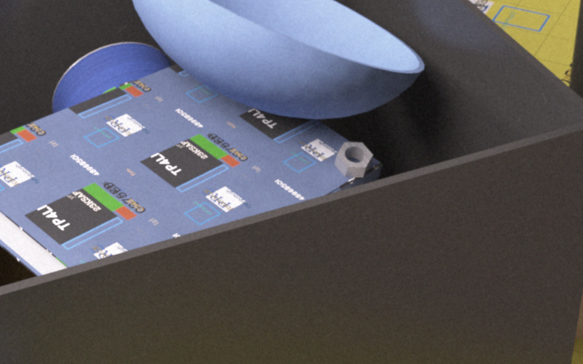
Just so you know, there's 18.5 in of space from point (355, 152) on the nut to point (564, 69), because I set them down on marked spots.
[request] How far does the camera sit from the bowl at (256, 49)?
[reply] The camera is 26.5 in from the bowl at (256, 49).
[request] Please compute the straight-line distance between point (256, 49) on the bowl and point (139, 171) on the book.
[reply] Straight line: 3.8 in.
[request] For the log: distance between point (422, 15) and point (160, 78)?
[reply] Straight line: 6.5 in.
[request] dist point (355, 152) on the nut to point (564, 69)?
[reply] 18.5 in
